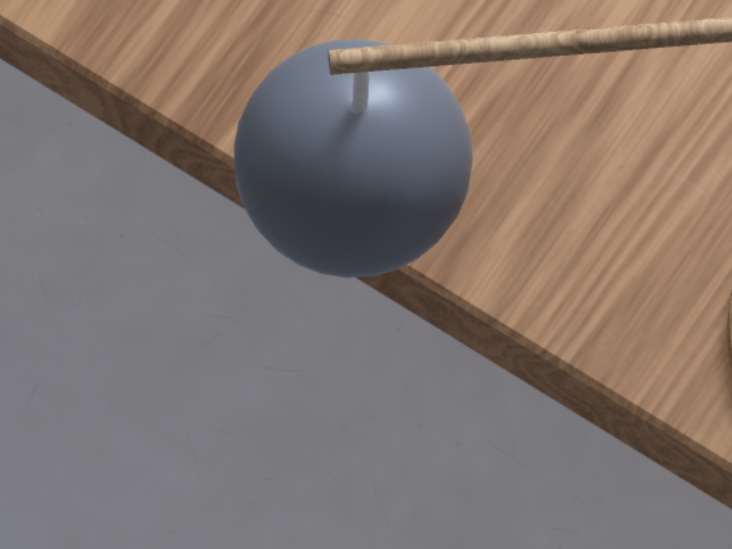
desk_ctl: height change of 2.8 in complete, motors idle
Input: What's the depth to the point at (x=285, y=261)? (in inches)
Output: Around 84.2 in.
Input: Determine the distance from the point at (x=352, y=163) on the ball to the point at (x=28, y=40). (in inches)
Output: Around 10.1 in.
